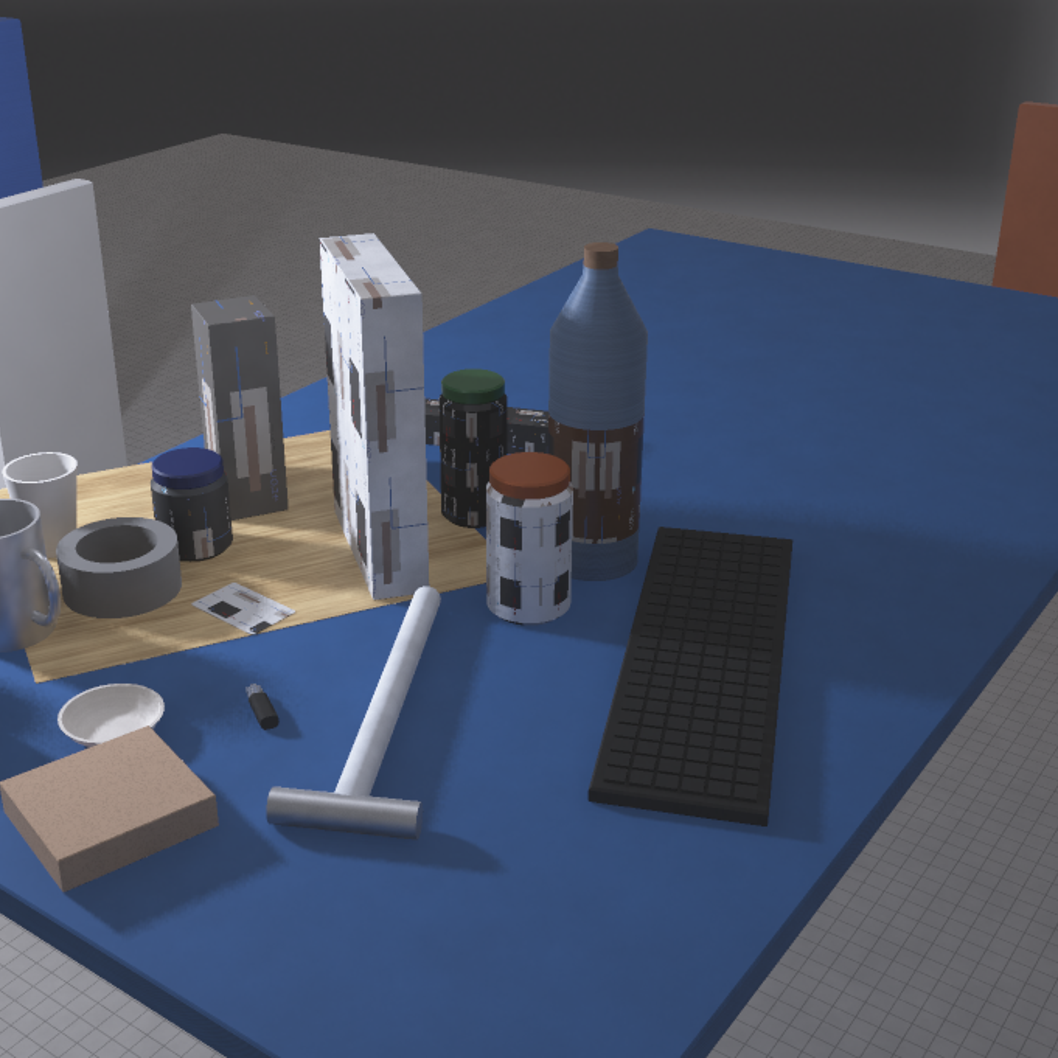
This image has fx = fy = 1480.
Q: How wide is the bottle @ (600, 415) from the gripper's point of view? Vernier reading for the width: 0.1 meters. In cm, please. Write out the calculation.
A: True size = 10.0 cm (given)
Answer: 10.0 cm
